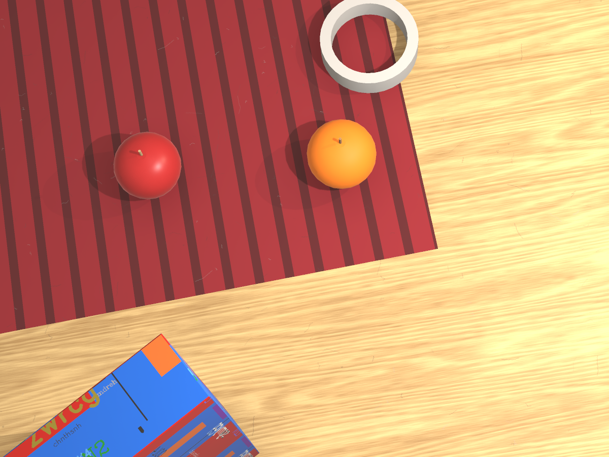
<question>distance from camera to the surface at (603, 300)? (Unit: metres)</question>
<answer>Close to 1.118 meters.</answer>
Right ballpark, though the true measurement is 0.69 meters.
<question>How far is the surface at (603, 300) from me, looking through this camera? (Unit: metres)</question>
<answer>You said it's 0.69 meters.</answer>
